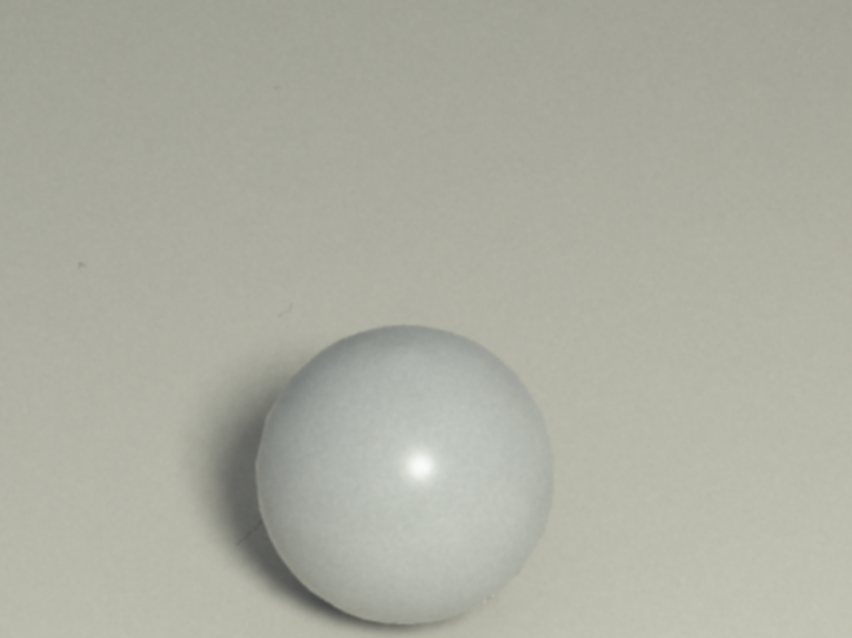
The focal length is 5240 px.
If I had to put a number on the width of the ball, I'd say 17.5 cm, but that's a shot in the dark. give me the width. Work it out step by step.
Distance from the camera ~ 74.0 cm
Edges: (256, 474), (553, 474)
Apparent size = 553 - 256 = 297 px
Real size = distance from the camera * apparent size / focal length = 74.0 * 297 / 5240 = 4.2 cm
